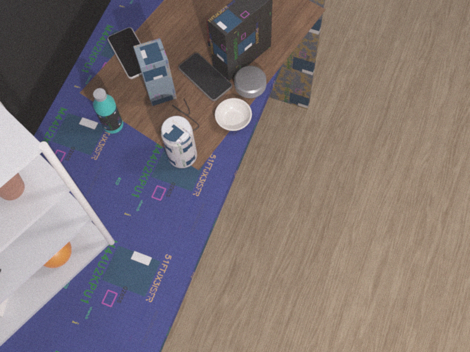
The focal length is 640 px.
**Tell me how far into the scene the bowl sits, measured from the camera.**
1.68 metres

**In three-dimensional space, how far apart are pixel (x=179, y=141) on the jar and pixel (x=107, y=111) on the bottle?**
0.21 metres

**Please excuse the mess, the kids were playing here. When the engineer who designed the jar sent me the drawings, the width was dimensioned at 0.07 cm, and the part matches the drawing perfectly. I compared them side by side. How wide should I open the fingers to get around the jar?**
That 0.07 cm doesn't fit this picture. I'd estimate 0.07 metres.

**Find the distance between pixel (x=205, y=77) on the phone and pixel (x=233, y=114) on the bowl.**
0.14 metres

